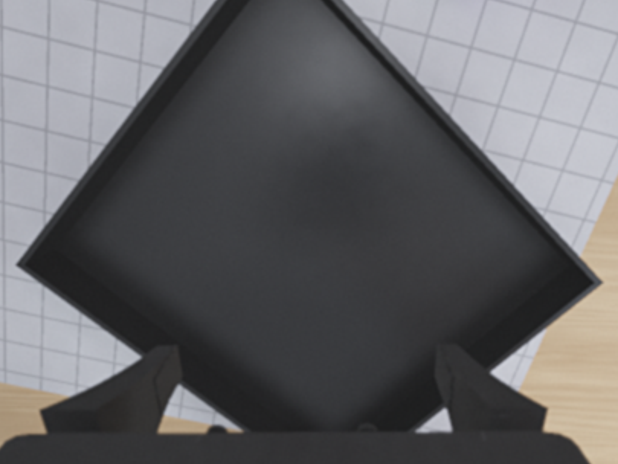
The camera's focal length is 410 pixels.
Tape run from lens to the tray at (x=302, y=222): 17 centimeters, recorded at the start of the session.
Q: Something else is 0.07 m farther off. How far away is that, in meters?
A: 0.24
